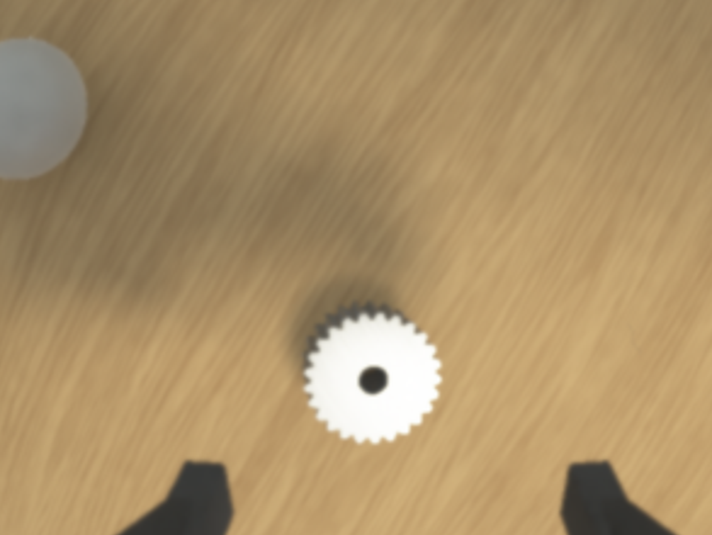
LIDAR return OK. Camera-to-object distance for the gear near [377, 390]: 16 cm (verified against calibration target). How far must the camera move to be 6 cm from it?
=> 10 cm
